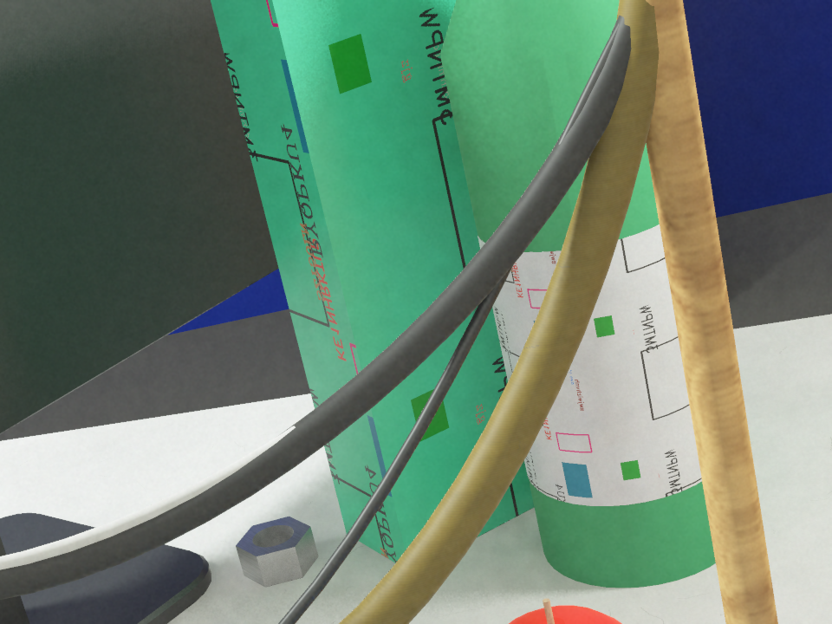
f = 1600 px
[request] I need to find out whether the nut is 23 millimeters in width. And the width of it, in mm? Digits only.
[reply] 36
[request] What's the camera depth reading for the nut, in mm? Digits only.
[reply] 747
